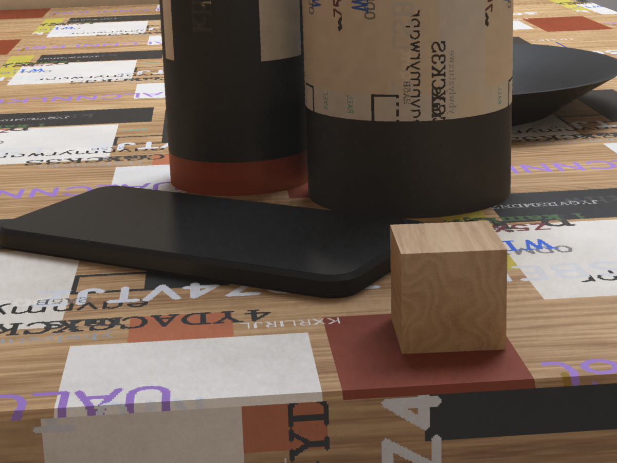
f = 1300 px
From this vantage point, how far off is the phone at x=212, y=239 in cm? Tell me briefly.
It's about 48cm away.

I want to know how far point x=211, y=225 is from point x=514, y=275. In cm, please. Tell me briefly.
Around 12cm, point to point.

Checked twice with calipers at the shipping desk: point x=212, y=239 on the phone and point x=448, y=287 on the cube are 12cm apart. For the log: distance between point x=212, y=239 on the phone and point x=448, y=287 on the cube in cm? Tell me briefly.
Straight line: 12cm.

